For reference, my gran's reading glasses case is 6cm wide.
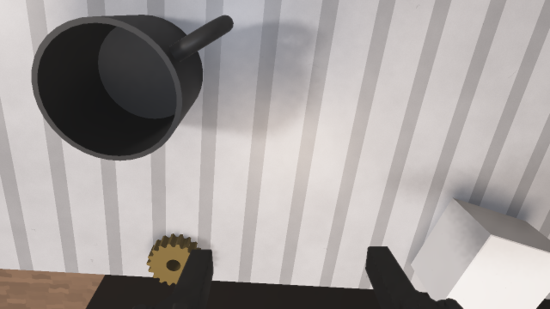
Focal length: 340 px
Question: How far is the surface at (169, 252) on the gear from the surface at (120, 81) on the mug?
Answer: Close to 15cm.

